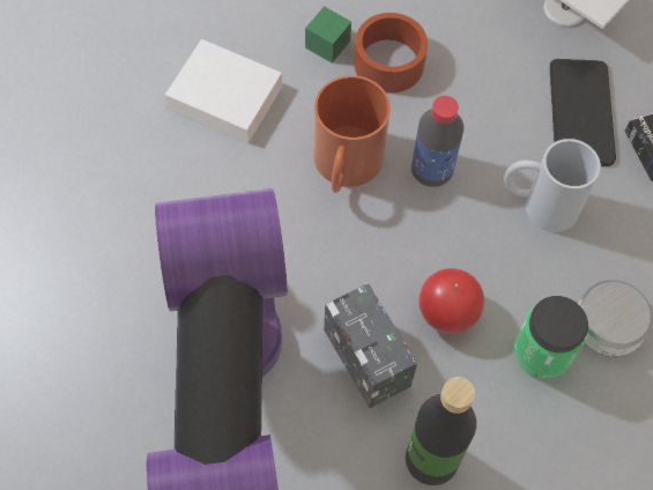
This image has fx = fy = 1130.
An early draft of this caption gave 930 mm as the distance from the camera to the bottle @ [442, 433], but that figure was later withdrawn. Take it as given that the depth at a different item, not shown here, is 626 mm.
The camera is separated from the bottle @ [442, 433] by 1099 mm.
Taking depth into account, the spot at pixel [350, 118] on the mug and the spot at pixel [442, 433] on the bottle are 477 mm apart.
